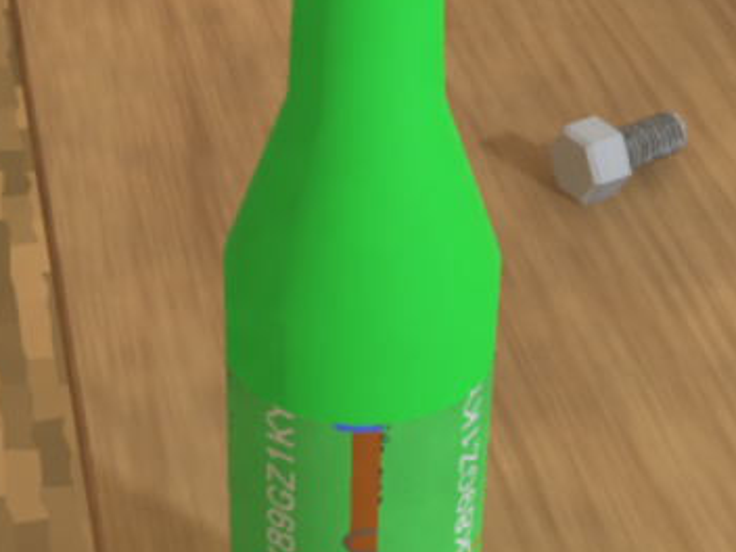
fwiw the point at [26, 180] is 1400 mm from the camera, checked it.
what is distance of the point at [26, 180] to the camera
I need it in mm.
1400 mm.
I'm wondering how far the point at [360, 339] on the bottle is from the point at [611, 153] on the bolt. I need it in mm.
Around 228 mm.
